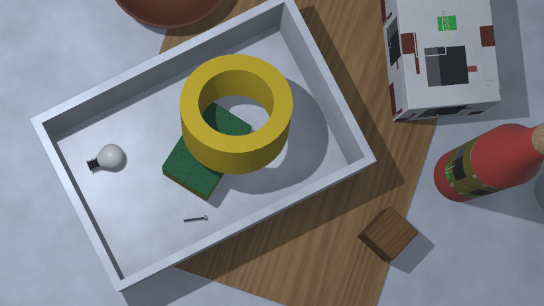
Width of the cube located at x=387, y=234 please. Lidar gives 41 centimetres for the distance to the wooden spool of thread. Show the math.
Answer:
Distance from the camera: about 82.0 cm
Endpoints: (372, 219), (402, 248)
Size in the image = sqrt((402 - 372)^2 + (248 - 219)^2) = 42 px
Focal length: about 760 px
True size = distance from the camera * size in the image / focal length = 82.0 * 42 / 760 = 4.5 cm
